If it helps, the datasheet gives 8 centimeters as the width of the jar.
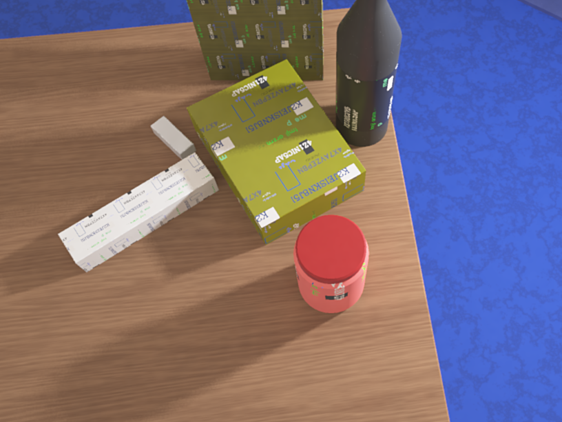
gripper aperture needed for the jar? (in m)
0.08 metres
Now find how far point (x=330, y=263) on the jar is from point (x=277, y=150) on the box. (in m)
Around 0.206 metres
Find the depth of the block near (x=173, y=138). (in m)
Around 0.817 metres
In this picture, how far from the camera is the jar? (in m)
Around 0.638 metres
